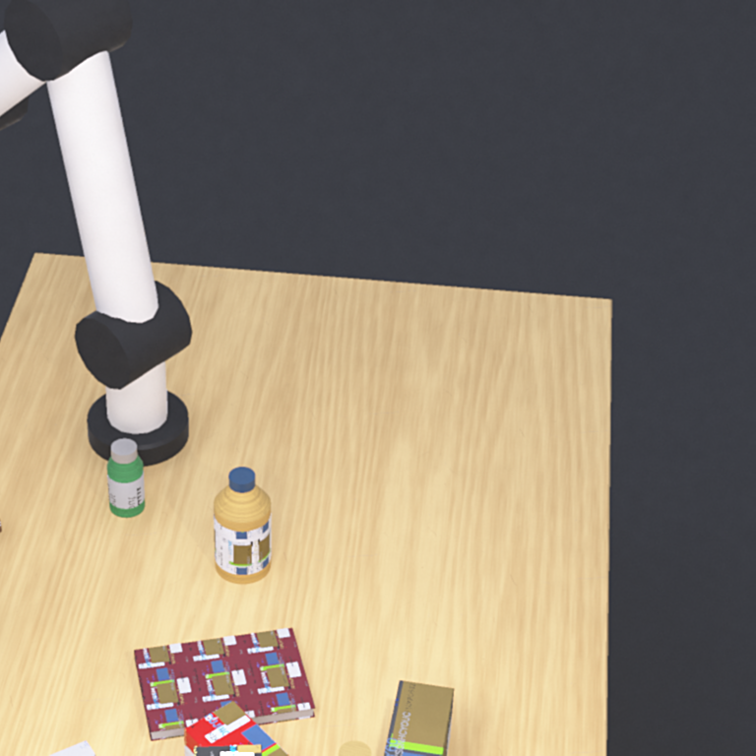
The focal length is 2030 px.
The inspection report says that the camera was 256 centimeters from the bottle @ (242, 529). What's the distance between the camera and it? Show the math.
Depth = 256.0 cm (from the question)
There's nothing to calculate: the depth is 256.0 cm.
